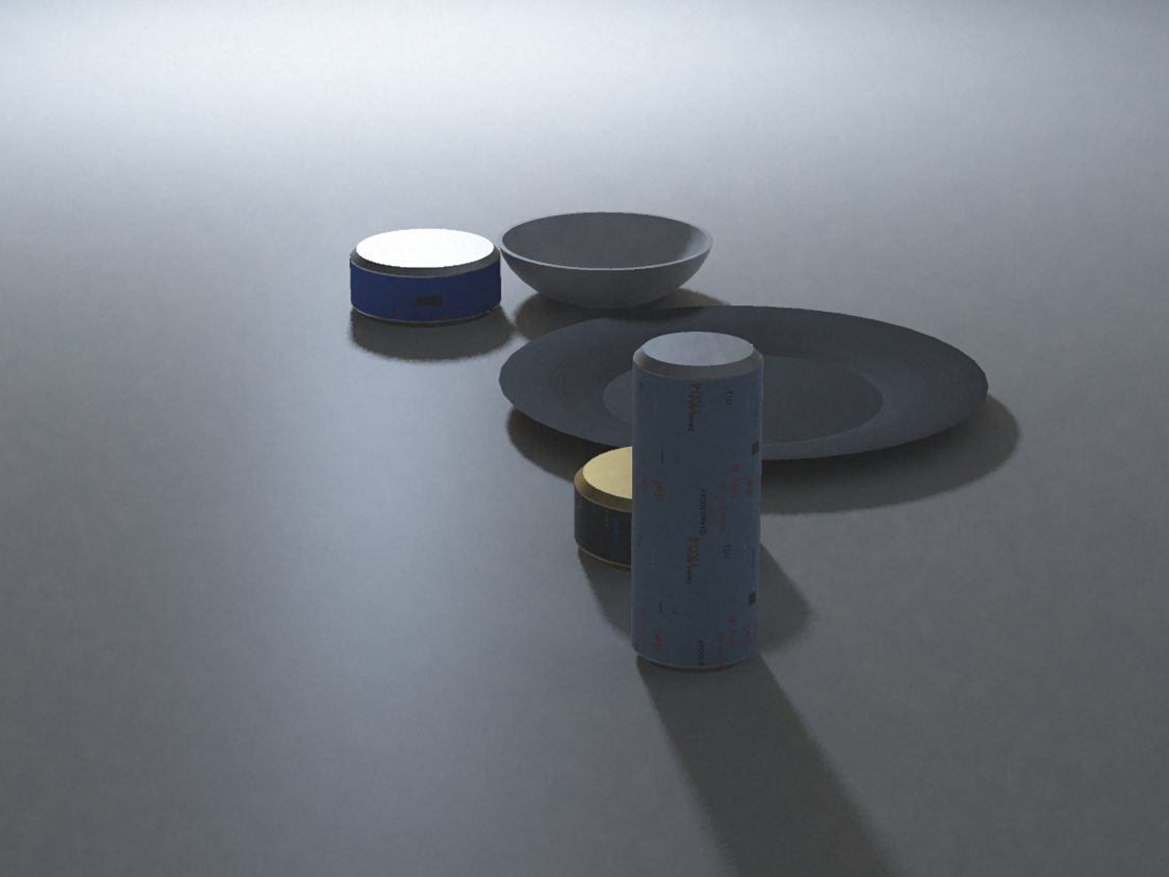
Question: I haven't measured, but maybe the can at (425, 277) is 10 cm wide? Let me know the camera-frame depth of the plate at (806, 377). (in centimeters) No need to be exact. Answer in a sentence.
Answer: The z-distance from the camera to the plate at (806, 377) is 167 cm.

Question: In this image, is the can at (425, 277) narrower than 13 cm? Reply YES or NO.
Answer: YES

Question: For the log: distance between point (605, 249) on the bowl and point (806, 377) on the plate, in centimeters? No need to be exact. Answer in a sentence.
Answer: Measured point to point, point (605, 249) on the bowl and point (806, 377) on the plate are 23 cm apart.

